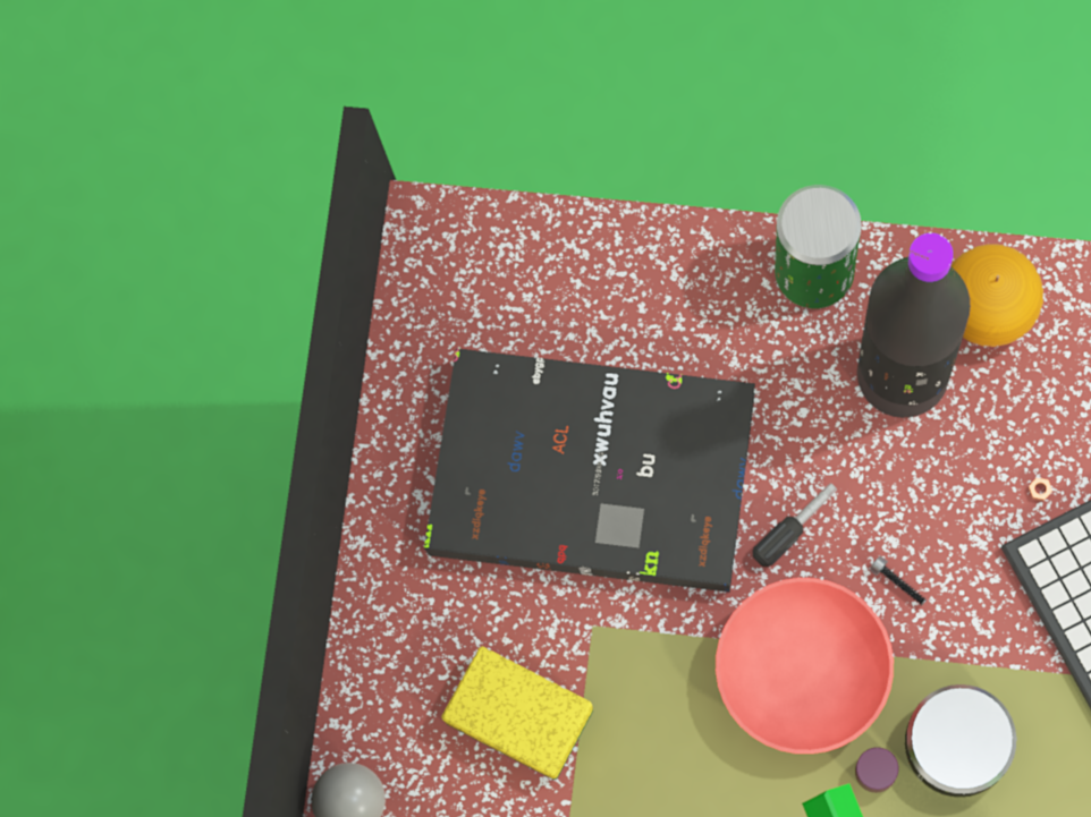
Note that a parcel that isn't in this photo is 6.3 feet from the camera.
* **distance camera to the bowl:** 6.3 feet
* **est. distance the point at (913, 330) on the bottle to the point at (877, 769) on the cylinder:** 1.2 feet
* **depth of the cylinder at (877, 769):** 6.2 feet
